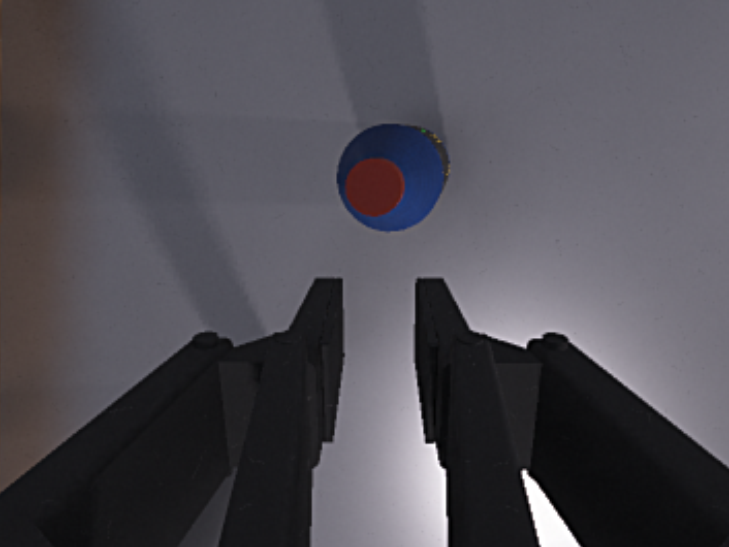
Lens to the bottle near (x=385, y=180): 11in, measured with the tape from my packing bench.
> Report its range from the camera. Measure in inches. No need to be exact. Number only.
11
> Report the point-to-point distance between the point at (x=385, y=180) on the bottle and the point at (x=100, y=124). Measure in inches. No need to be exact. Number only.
13
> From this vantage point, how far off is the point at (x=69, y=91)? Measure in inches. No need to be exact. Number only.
19
